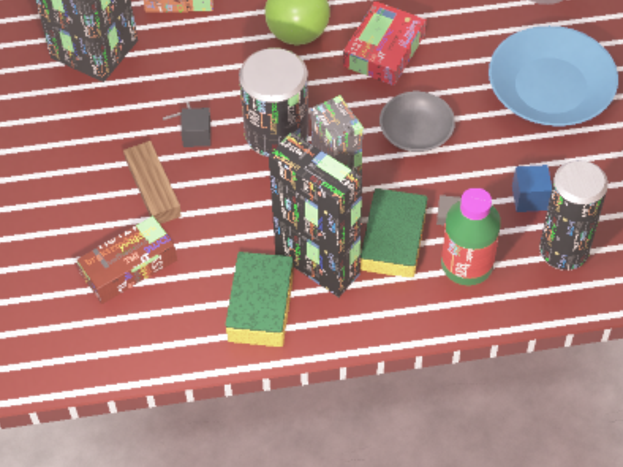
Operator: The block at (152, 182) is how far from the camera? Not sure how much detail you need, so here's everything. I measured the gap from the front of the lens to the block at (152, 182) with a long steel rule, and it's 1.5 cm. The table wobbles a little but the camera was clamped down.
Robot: 1.5 cm can't be right. It looks like about 1.54 m.
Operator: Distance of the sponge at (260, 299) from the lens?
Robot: about 1.44 m
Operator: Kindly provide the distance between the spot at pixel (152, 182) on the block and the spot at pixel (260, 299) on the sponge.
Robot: about 0.2 m
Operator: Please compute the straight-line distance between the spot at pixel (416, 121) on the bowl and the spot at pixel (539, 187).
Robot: about 0.18 m
